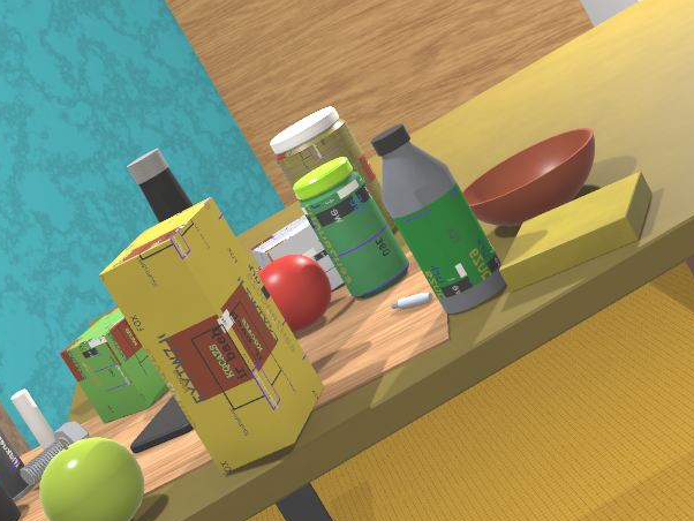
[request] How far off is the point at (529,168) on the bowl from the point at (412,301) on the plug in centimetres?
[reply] 21.8 centimeters
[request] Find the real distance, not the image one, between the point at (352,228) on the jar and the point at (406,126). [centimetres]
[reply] 365.9 centimeters
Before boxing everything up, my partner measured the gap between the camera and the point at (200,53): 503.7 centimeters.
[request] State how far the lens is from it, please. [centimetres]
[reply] 503.7 centimeters
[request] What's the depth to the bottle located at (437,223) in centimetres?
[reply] 109.1 centimeters
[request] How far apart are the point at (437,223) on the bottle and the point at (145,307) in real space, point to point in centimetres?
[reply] 23.3 centimeters
